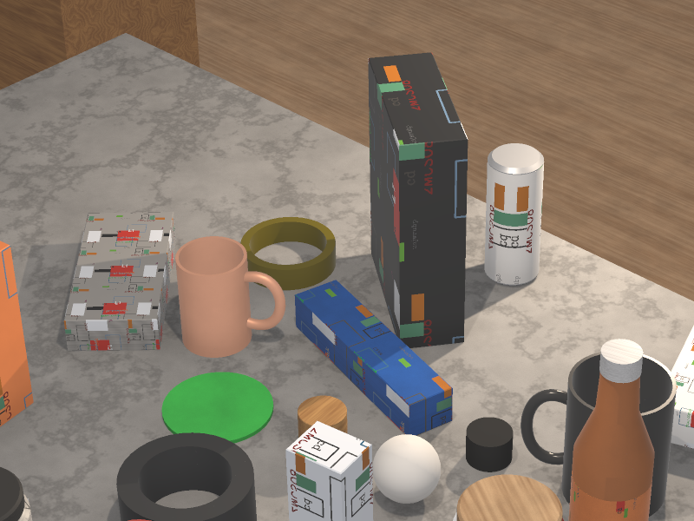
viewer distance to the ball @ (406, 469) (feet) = 4.9
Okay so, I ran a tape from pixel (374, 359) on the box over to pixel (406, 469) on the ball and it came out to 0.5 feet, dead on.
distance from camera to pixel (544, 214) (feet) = 10
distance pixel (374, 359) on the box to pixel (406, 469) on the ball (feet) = 0.5
